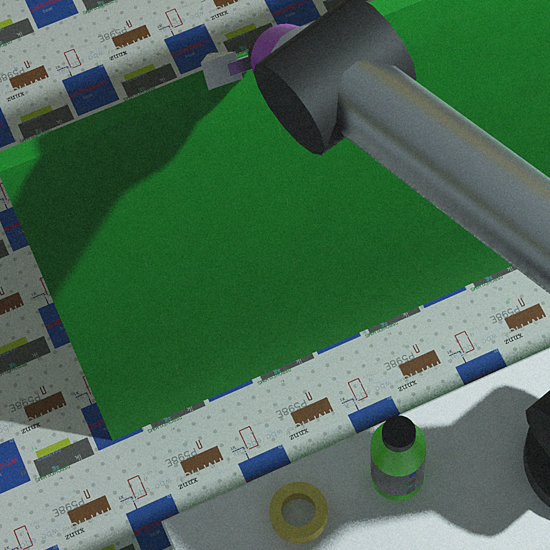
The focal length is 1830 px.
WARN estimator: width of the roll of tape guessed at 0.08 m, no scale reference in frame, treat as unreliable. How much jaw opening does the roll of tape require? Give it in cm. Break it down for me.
Distance from the camera: about 168.6 cm
Opposite edges: (269, 517), (327, 508)
Size in pixels = sqrt((327 - 269)^2 + (517 - 508)^2) = 59 px
Actual size = distance from the camera * size in pixels / focal length = 168.6 * 59 / 1830 = 5.4 cm
